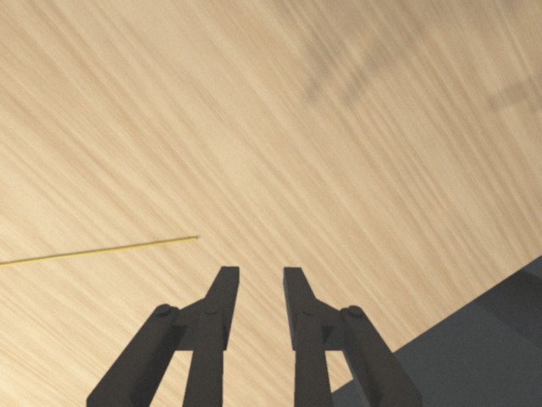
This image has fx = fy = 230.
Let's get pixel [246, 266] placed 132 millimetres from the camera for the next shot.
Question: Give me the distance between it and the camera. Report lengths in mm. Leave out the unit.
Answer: 235

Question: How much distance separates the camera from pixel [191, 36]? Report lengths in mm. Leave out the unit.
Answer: 187

